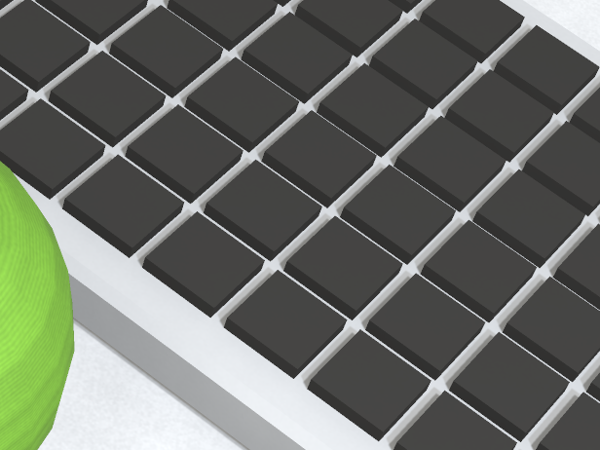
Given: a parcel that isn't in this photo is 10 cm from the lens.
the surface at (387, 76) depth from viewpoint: 47.8 cm
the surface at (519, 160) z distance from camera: 47.3 cm
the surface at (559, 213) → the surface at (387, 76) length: 4.6 cm
